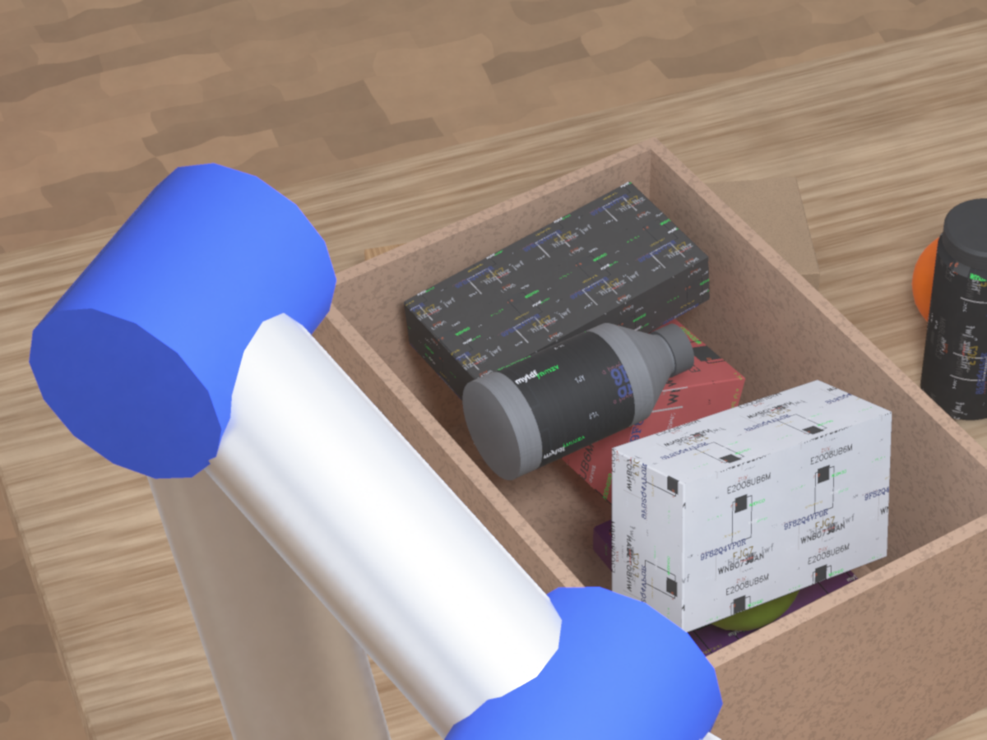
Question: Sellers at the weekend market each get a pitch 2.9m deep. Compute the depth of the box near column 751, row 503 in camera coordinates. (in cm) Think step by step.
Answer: Physical span ≈ 10.9 cm
Edges: (722, 412), (783, 595)
Span in pixels = √((783 − 722)² + (595 − 412)²) = 193 px
Focal length ≈ 3220 px
Depth = focal length × physical span / span in pixels = 3220 × 10.9 / 193 = 181.9 cm
